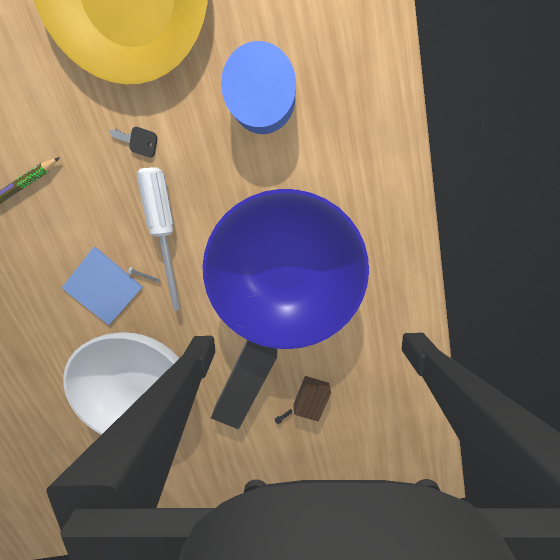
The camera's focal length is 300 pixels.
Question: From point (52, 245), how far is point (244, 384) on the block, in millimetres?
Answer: 249 millimeters.

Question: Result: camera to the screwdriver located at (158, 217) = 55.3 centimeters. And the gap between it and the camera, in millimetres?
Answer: 553 millimeters.

